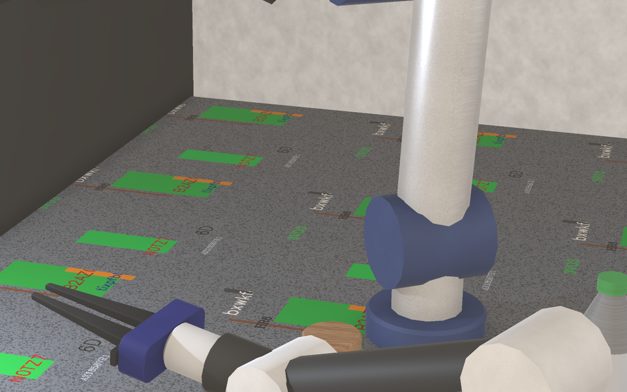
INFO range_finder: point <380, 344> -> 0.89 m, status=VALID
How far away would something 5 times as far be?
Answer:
4.45 m.
